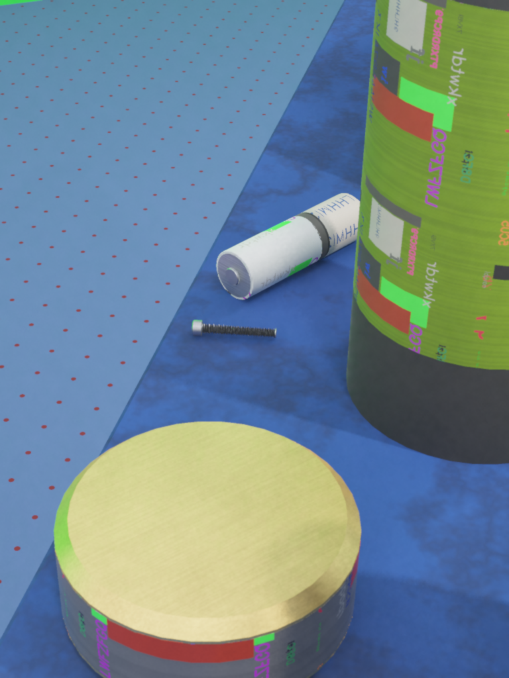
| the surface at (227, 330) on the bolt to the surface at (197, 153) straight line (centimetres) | 182.4 |
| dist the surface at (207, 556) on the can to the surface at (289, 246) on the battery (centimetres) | 19 |
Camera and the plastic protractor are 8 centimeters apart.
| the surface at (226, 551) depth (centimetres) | 31.3 |
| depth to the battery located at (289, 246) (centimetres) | 47.5 |
